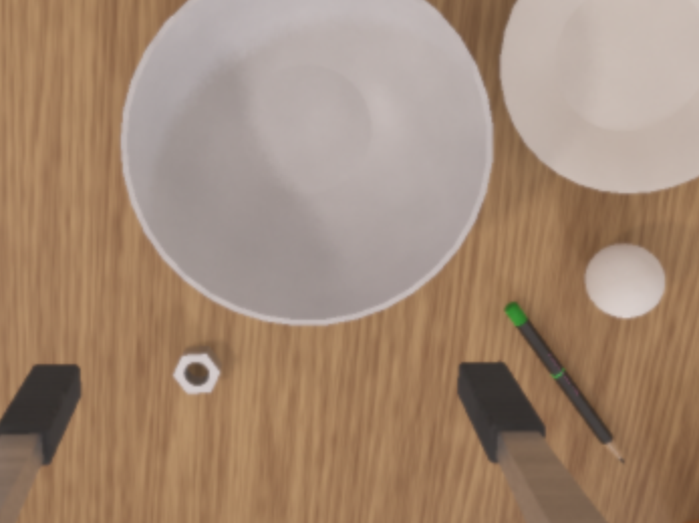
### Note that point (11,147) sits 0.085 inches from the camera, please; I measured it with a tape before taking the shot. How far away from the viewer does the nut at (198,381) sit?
21.4 inches

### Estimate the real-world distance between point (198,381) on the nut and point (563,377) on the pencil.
8.9 inches

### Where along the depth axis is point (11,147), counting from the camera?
Roughly 19.7 inches. The 0.085 inches figure must have the wrong number or unit.

